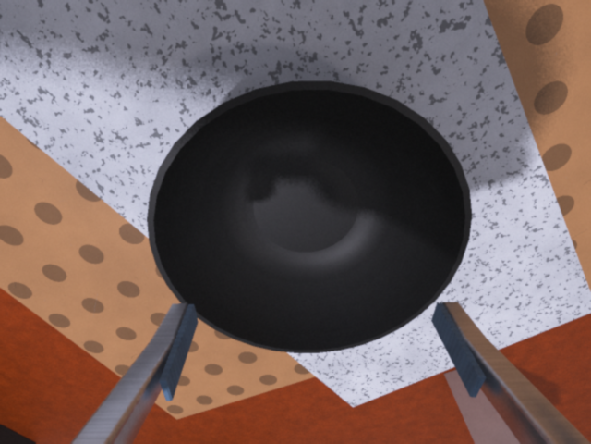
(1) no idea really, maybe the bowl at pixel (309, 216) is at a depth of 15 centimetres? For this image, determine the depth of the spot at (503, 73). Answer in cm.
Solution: 15 centimetres
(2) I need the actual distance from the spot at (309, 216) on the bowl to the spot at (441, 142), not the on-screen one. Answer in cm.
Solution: 9 centimetres
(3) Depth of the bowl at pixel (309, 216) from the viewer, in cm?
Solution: 19 centimetres
